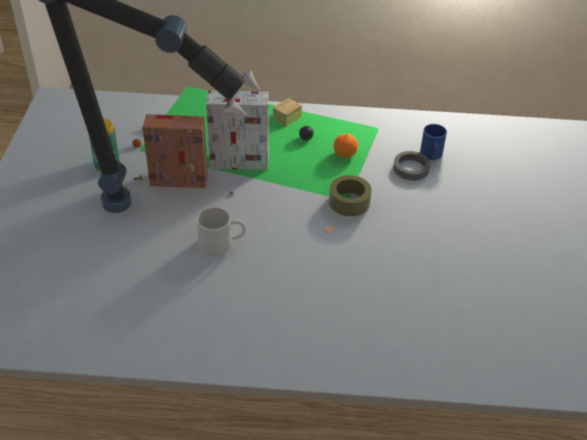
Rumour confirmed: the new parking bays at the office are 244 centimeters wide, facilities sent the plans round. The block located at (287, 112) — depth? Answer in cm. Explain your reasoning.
True span: about 8.7 cm
Edge pixels: (274, 120), (299, 104)
Apparent span = sqrt((299 - 274)^2 + (120 - 104)^2) = 30 px
Focal length: about 820 px
Depth = focal length * true span / apparent span = 820 * 8.7 / 30 = 237.8 cm
